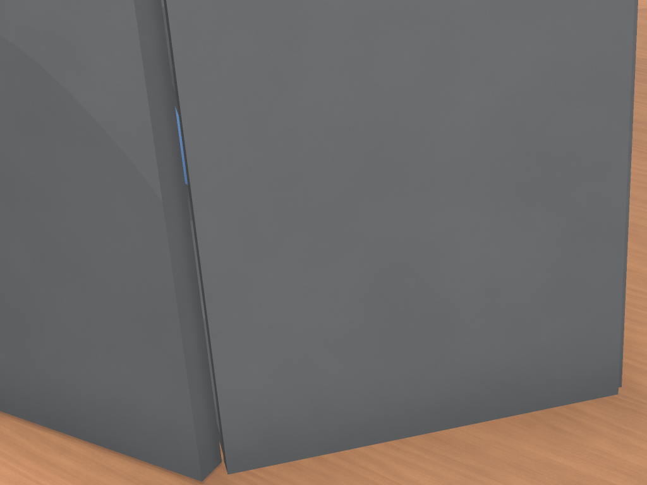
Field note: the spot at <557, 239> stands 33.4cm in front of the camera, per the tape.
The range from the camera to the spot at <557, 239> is 33.4cm.
